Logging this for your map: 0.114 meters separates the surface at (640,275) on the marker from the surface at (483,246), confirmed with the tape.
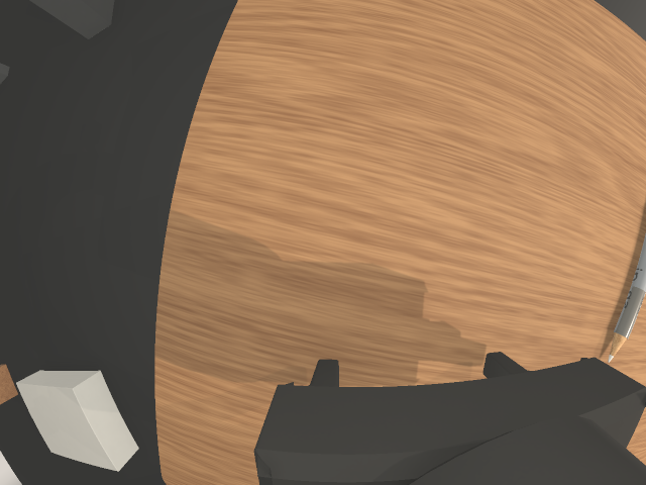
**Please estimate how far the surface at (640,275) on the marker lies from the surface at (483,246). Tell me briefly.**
0.114 meters

